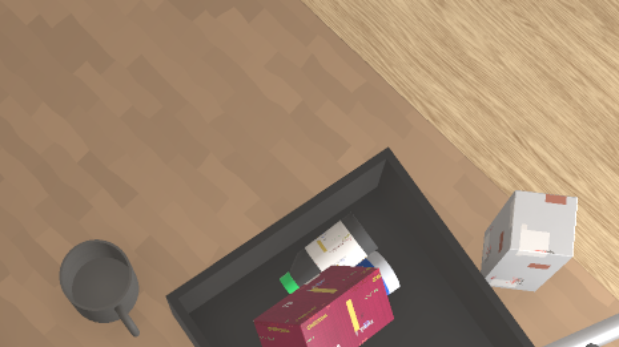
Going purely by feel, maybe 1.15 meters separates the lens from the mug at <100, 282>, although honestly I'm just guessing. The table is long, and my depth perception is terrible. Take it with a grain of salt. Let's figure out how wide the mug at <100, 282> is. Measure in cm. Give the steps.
Depth: about 149.6 cm
Endpoints: (62, 289), (138, 287)
Apparent span = sqrt((138 - 62)^2 + (289 - 287)^2) = 76 px
Focal length: about 1310 px
Physical span = depth * apparent span / focal length = 149.6 * 76 / 1310 = 8.7 cm
